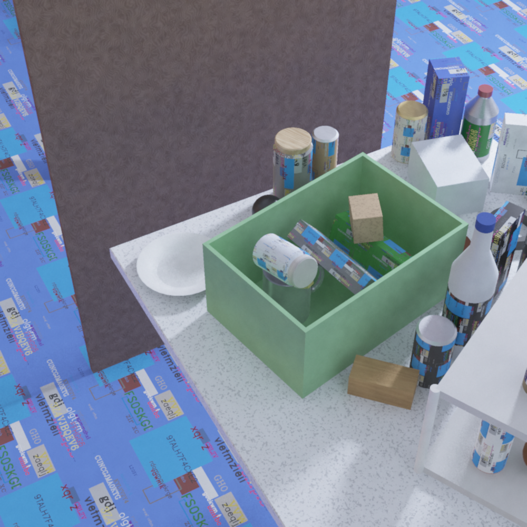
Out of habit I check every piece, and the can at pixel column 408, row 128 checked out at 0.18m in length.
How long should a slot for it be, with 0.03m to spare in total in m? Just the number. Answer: 0.21
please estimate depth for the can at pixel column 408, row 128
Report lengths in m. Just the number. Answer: 2.66
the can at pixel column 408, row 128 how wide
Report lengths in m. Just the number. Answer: 0.09
